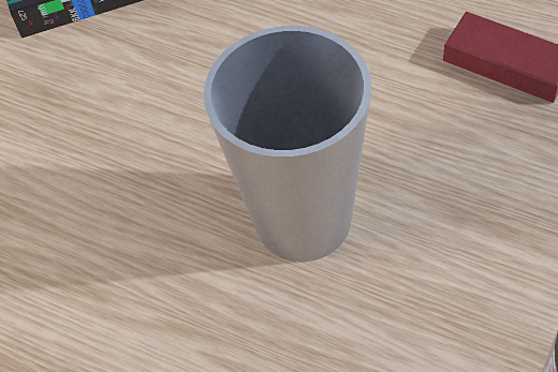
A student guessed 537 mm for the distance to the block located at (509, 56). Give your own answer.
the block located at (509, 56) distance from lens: 483 mm
